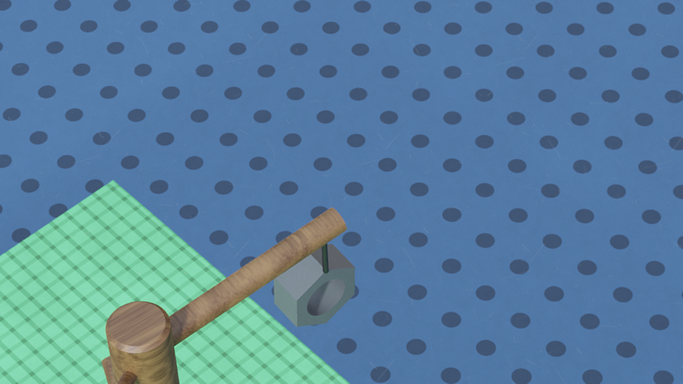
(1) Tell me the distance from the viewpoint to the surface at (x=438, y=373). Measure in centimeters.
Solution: 231.1
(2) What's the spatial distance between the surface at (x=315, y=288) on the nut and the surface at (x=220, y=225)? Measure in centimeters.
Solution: 154.3
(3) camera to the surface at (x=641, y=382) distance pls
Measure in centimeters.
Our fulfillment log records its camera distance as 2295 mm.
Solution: 229.5
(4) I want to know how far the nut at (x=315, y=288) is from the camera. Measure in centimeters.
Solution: 92.1
